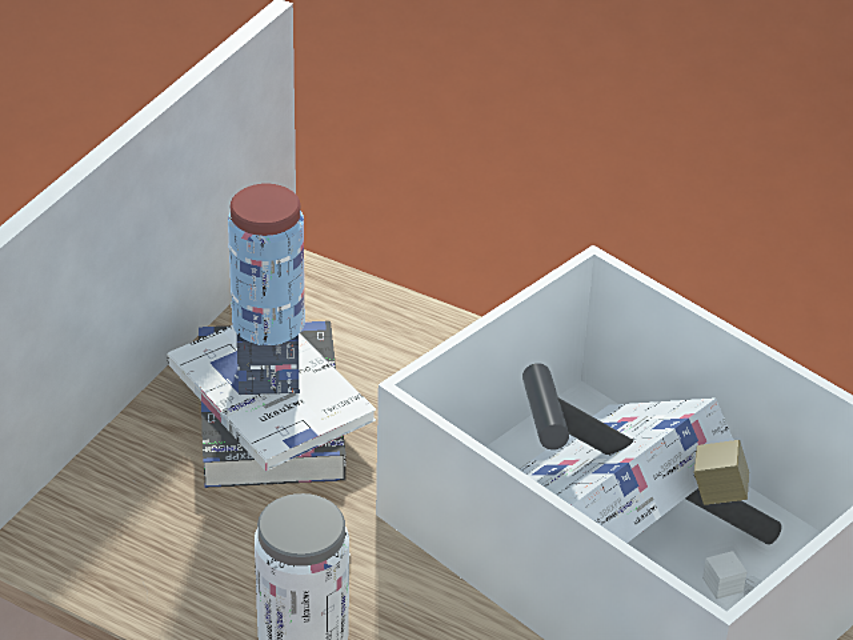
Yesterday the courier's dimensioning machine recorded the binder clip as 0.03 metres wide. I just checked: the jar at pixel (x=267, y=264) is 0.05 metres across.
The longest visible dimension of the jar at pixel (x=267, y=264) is 0.11 metres.
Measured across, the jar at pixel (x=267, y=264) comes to 0.05 metres.
